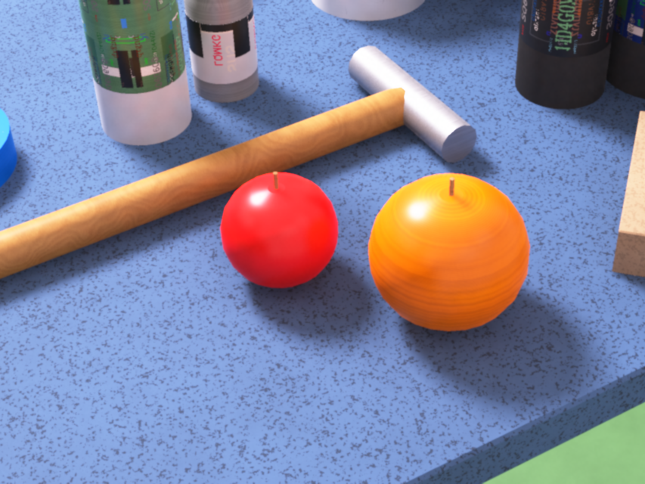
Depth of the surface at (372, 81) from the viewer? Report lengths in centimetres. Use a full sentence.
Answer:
The camera sees the surface at (372, 81) at a depth of 79.3 centimeters.
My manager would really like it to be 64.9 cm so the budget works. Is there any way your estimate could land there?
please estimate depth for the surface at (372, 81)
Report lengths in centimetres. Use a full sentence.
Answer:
The surface at (372, 81) is at a depth of 79.3 centimeters.
